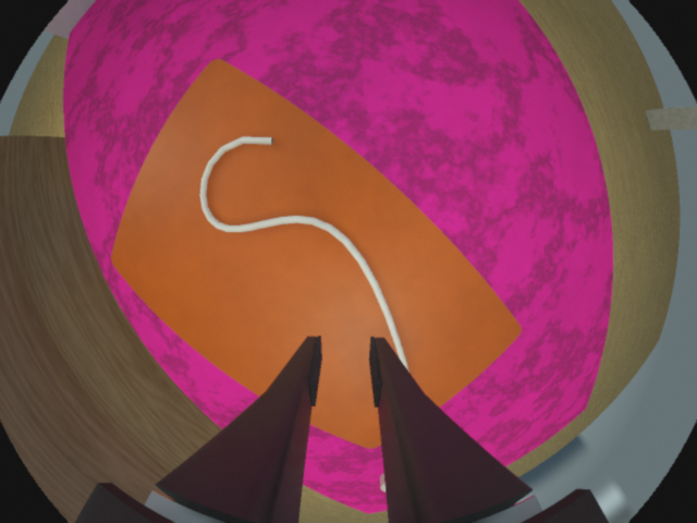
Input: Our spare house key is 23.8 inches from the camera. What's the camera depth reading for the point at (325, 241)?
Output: I'd say 6.1 inches.
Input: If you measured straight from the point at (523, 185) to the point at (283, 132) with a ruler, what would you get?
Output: About 7.1 inches.
